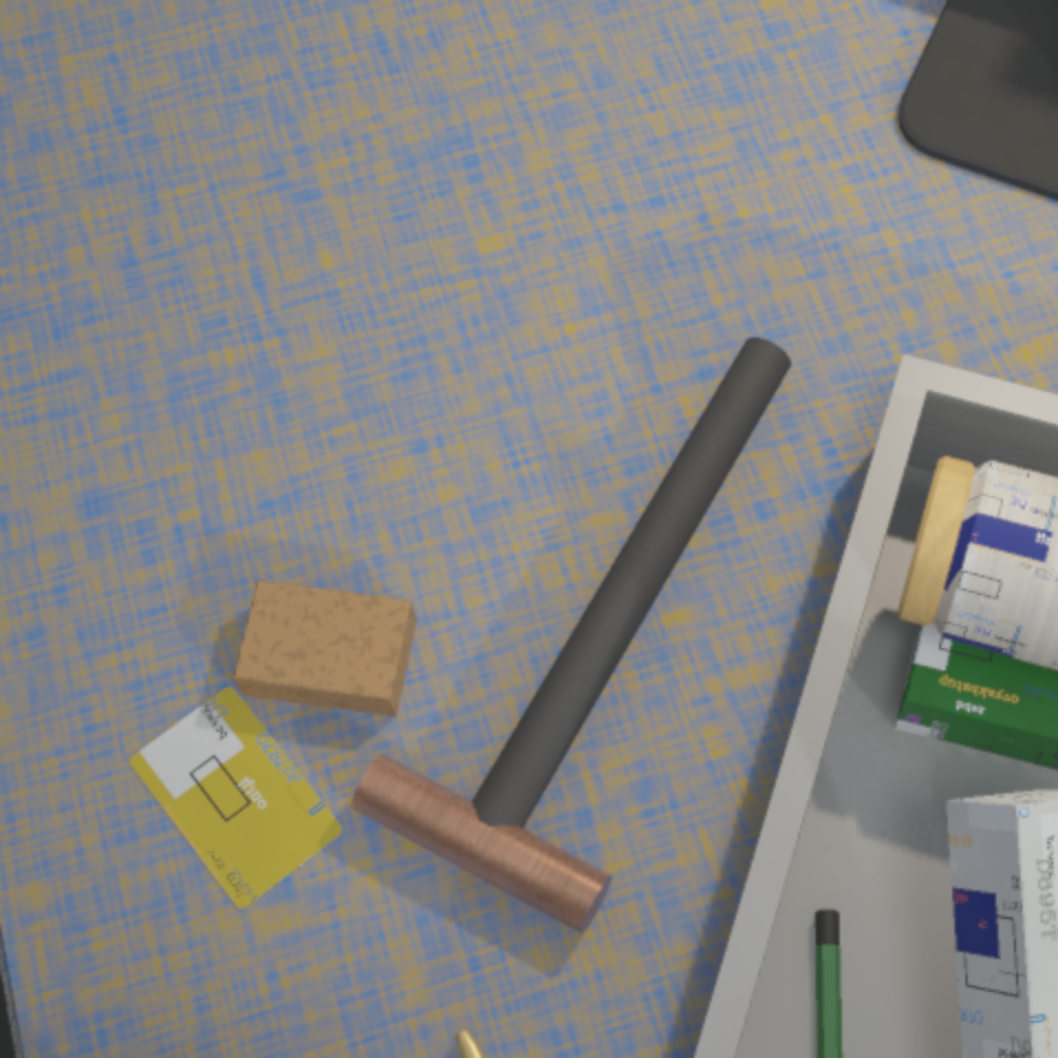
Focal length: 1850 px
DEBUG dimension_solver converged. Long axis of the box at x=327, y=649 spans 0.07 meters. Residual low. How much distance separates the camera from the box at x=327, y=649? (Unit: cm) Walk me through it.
Real span: about 7.0 cm (given)
Edge pixels: (243, 636), (407, 659)
Span in pixels = sqrt((407 - 243)^2 + (659 - 636)^2) = 166 px
Distance = focal length * real span / span in pixels = 1850 * 7.0 / 166 = 78.0 cm
